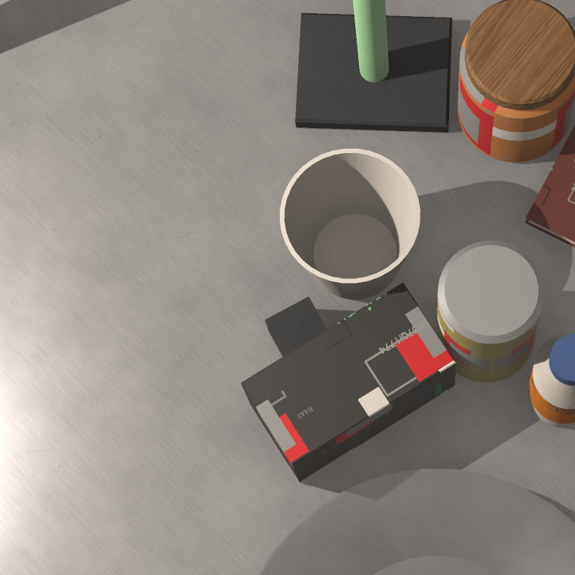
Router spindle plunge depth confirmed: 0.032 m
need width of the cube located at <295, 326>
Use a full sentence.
The true width of the cube located at <295, 326> is 0.03 m.

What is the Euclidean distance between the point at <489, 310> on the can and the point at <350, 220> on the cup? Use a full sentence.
The distance from the point at <489, 310> on the can to the point at <350, 220> on the cup is 0.18 m.

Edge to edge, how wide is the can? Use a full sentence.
The width across the can works out to 0.06 m.

